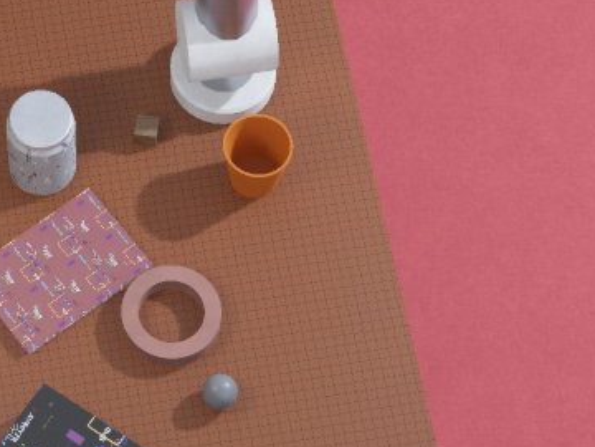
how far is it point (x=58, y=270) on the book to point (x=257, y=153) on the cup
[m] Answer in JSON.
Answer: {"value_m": 0.28}
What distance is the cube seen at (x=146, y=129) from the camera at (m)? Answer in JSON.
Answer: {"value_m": 2.92}
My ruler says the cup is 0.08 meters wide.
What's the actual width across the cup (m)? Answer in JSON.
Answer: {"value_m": 0.08}
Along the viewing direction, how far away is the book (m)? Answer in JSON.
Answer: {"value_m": 3.01}
